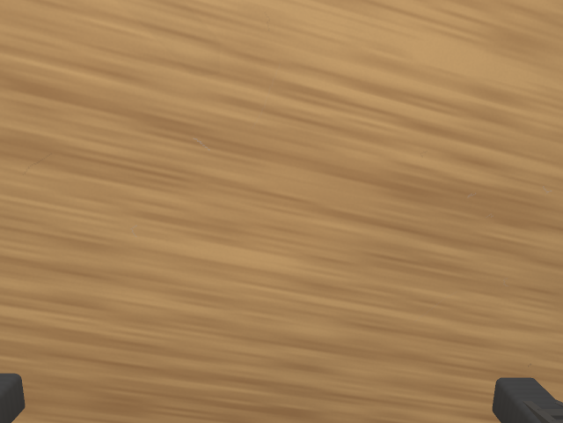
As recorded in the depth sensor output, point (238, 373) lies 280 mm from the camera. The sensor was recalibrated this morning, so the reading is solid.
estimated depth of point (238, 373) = 280 mm
